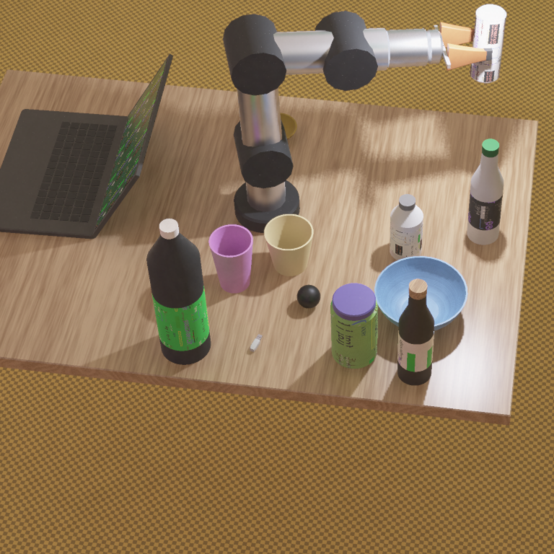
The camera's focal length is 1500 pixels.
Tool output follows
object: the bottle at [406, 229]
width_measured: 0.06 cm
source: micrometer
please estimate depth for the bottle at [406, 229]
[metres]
around 2.7 m
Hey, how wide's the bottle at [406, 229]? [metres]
0.06 cm can't be right. It looks like about 0.06 m.
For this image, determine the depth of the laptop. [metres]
around 2.91 m
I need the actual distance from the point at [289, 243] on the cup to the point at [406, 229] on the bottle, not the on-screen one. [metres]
around 0.23 m
